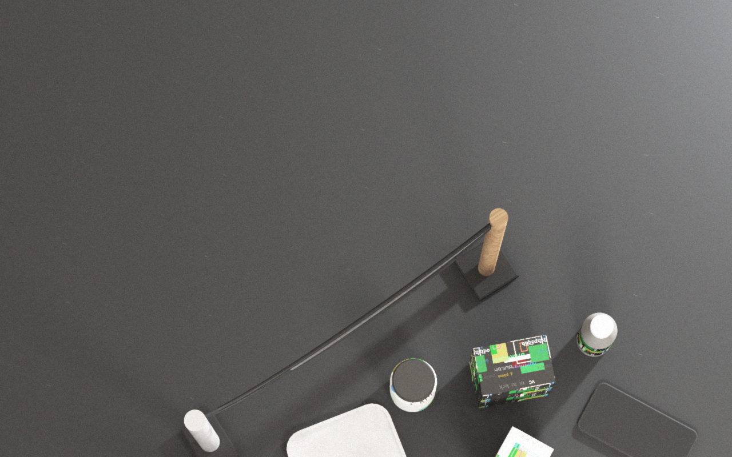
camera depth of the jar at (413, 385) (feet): 12
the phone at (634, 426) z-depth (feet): 12
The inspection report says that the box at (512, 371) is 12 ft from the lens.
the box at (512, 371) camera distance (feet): 12
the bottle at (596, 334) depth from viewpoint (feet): 12
